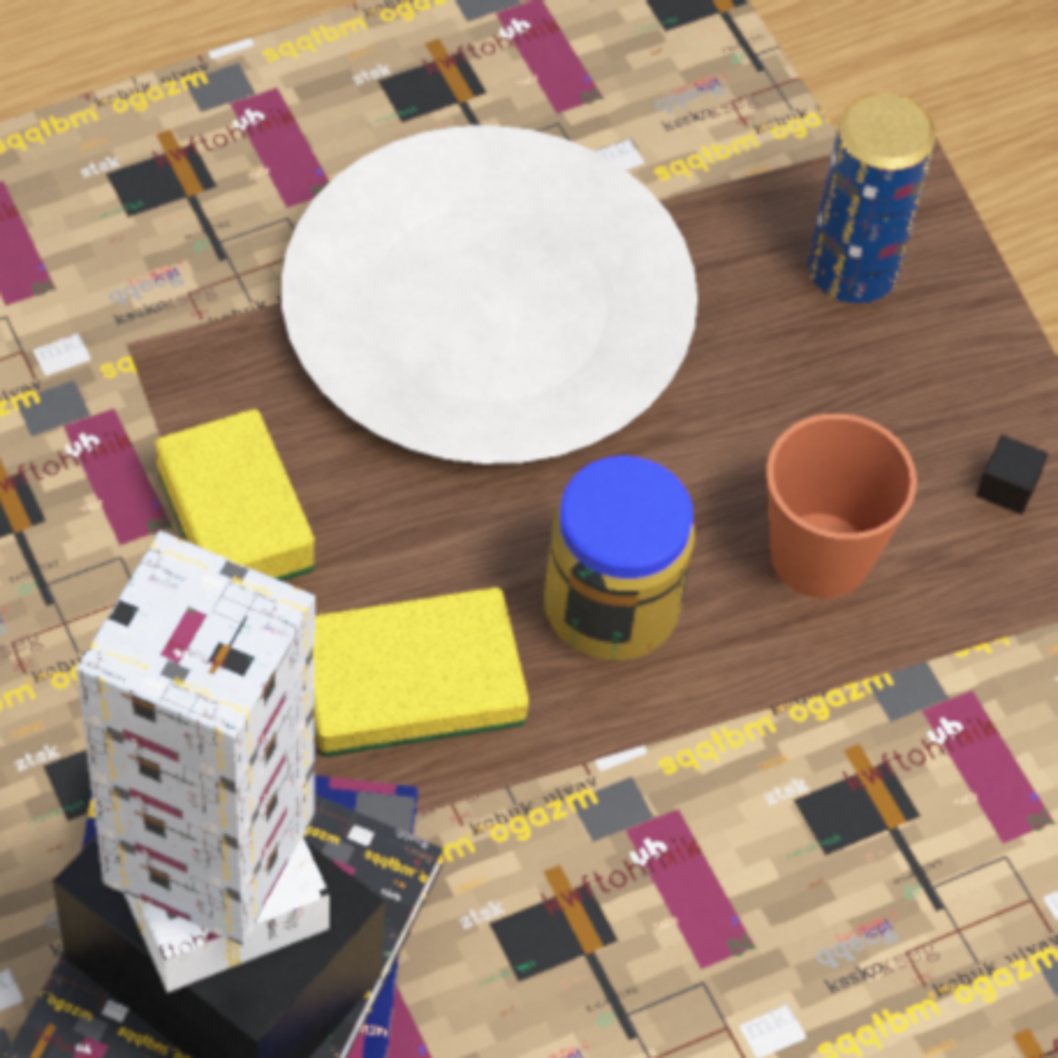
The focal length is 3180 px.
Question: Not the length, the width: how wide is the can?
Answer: 0.05 metres

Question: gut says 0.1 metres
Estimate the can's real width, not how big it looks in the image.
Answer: 0.05 metres

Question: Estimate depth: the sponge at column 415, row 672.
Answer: 1.68 metres

